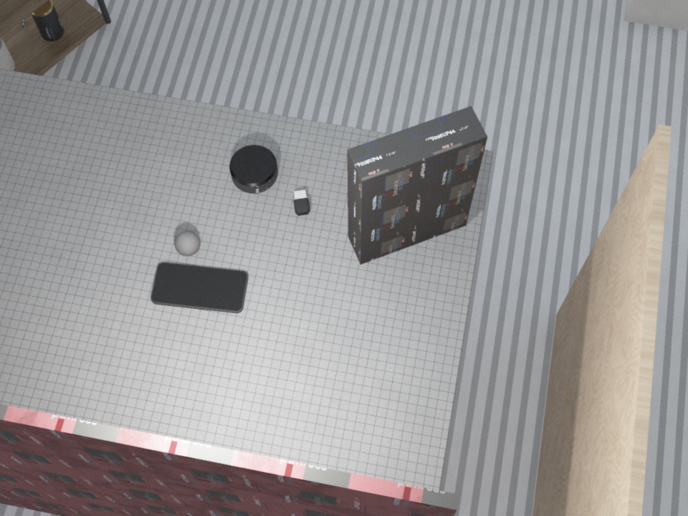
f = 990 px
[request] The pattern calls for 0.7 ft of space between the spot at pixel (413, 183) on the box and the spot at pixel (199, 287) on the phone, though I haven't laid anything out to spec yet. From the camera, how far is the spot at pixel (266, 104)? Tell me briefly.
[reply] I'd say 9 ft.
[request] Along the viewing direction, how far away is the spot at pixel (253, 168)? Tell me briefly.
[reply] 5.8 ft.
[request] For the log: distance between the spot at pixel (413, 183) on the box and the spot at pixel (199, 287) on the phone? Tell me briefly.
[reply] roughly 1.4 ft
